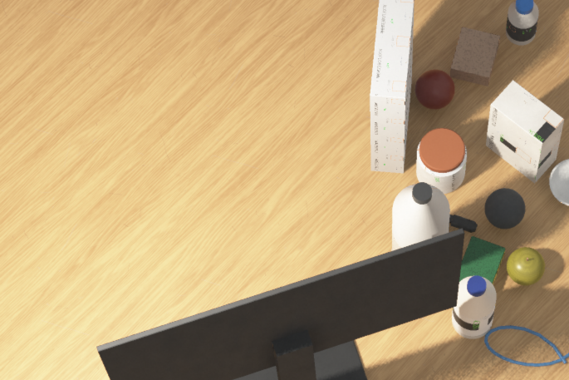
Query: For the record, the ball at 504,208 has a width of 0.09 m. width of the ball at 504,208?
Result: 0.09 m
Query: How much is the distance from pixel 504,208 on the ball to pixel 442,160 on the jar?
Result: 0.17 m
